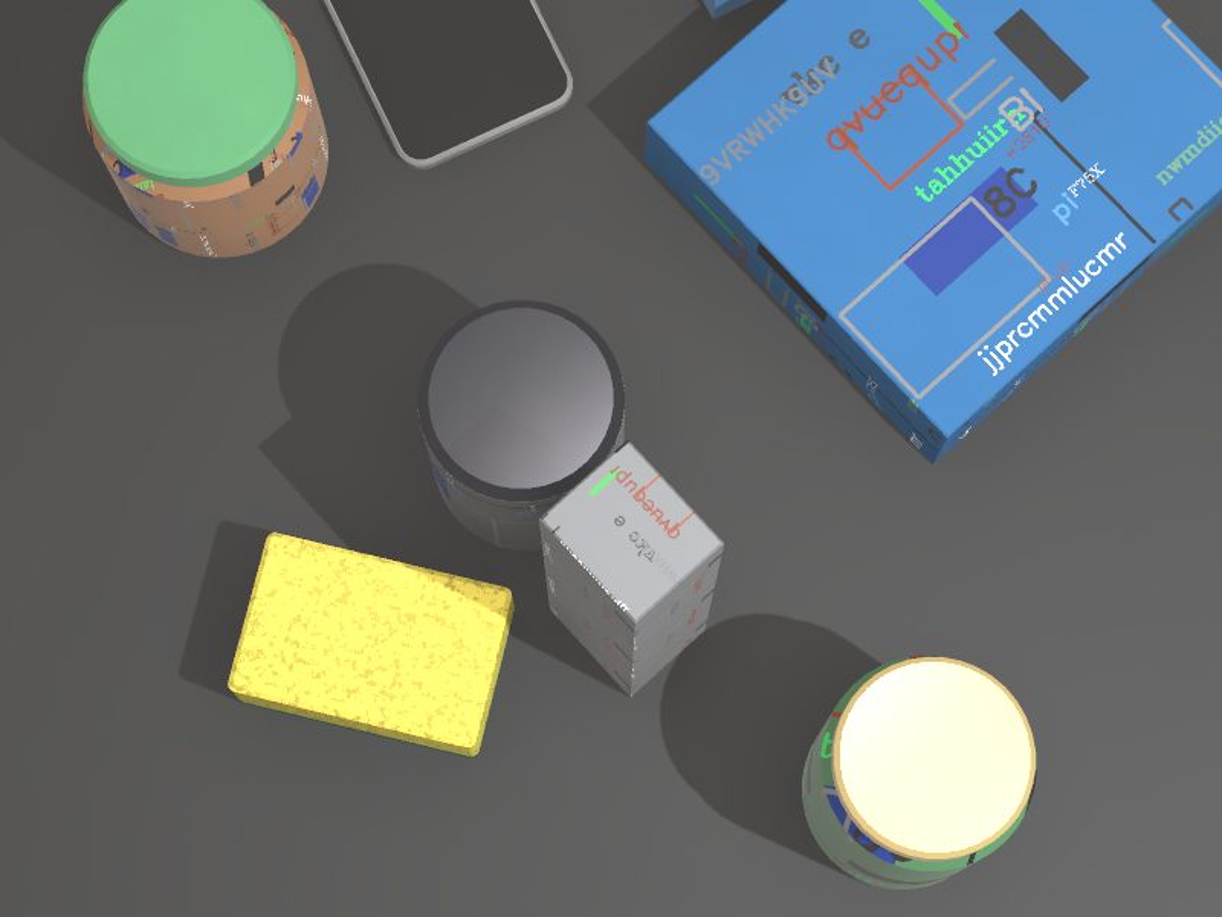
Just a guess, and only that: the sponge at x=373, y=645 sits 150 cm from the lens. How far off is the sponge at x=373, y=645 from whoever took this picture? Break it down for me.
Physical size ≈ 9.7 cm
Edges: (246, 614), (498, 675)
Size in the image = sqrt((498 - 246)^2 + (675 - 614)^2) = 259 px
Focal length ≈ 2980 px
Depth = focal length * physical size / size in the image = 2980 * 9.7 / 259 = 111.6 cm
